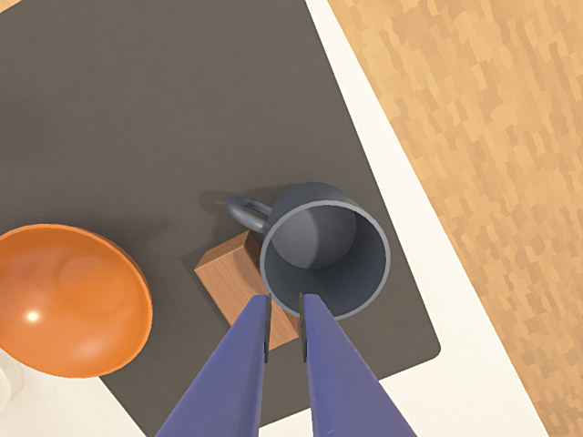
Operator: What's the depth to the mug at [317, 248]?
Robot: 0.289m.
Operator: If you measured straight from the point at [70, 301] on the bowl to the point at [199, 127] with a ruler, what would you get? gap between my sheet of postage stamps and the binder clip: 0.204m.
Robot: 0.221m.
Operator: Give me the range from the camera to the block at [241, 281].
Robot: 0.251m.
